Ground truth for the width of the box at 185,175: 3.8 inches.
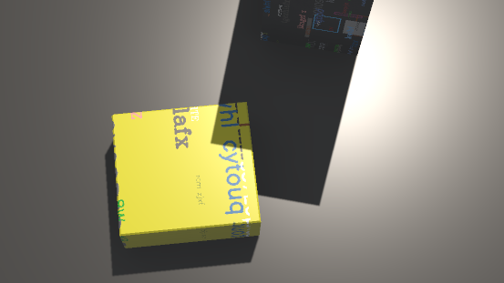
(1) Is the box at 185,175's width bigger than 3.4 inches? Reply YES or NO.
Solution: YES
